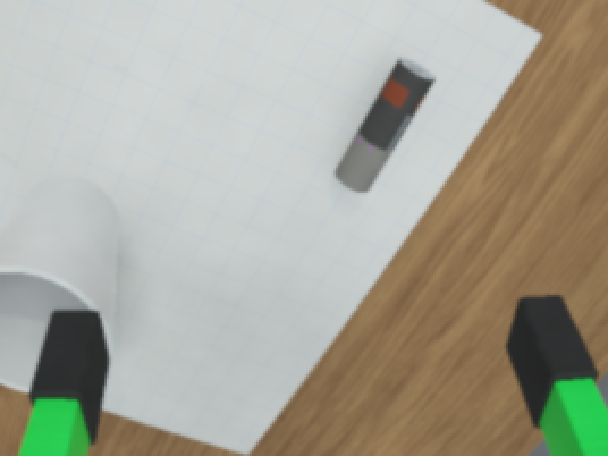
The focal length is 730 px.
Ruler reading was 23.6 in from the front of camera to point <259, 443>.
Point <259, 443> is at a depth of 23.6 in.
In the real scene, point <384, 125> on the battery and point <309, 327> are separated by 7 in, point to point.
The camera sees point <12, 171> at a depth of 17.4 in.
